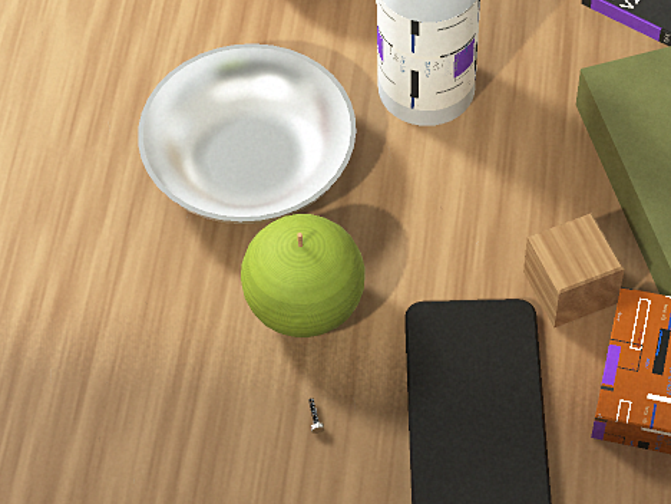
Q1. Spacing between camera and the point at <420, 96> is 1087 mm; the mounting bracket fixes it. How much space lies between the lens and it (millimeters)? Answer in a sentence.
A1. Relative to the camera, the point at <420, 96> sits at a depth of 1087 mm.

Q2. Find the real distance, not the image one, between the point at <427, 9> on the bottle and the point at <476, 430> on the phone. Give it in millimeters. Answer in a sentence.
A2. The 3D distance between the point at <427, 9> on the bottle and the point at <476, 430> on the phone comes to 226 mm.

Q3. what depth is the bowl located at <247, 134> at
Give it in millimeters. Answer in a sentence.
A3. Measured from the camera, the bowl located at <247, 134> is 1106 mm away.

